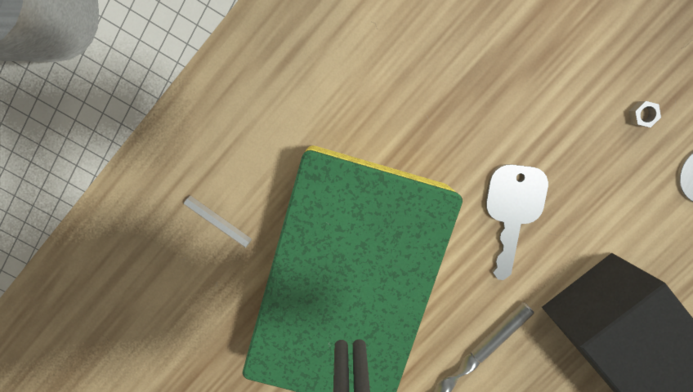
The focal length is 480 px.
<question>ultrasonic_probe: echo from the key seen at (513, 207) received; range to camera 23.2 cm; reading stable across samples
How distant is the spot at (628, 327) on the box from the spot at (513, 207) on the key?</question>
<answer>approximately 7 cm</answer>
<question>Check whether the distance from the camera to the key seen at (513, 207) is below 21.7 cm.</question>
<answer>nope</answer>
